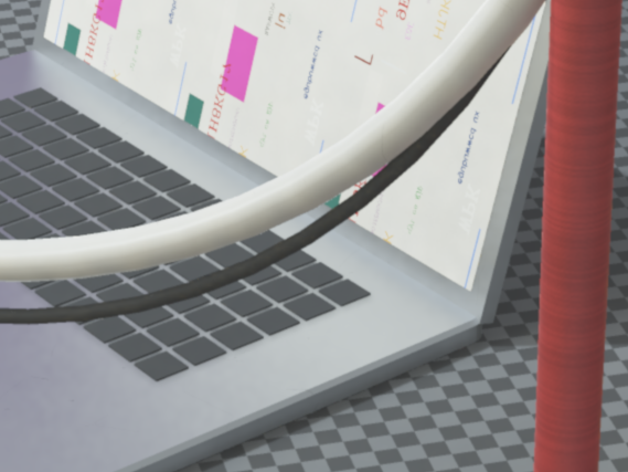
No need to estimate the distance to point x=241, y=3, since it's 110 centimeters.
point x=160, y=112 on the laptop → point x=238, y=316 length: 17.9 centimeters
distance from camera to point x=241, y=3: 110 centimeters
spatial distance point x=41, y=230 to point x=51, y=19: 18.3 centimeters
